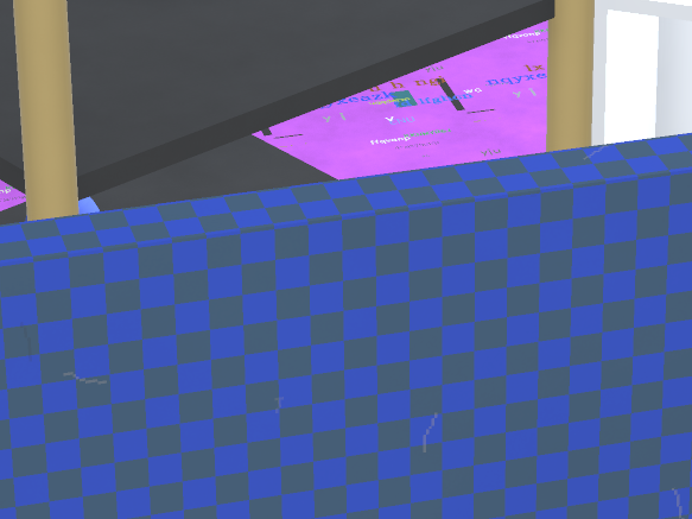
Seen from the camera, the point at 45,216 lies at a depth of 125 centimetres.
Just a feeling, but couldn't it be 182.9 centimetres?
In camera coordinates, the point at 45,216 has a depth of 125 centimetres.
